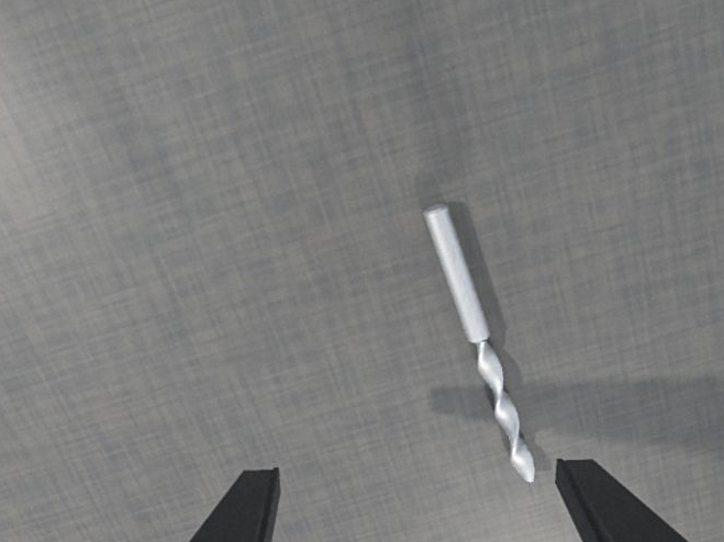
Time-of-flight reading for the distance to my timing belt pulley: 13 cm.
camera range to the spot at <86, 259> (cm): 16.2
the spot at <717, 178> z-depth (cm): 15.8
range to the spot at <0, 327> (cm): 16.7
